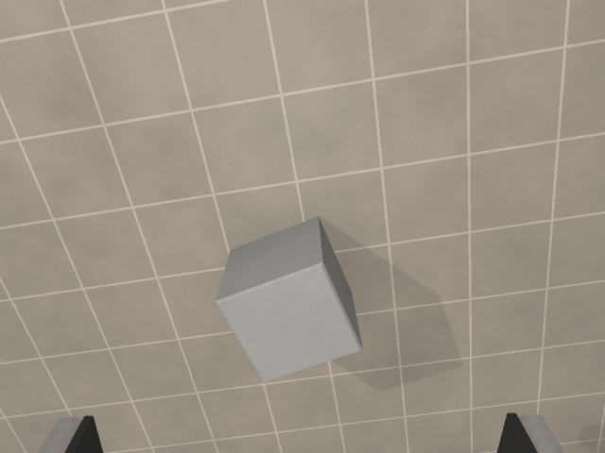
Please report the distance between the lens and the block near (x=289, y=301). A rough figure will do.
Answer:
23 centimeters
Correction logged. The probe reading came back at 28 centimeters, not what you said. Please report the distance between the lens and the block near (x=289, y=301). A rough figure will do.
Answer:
28 centimeters
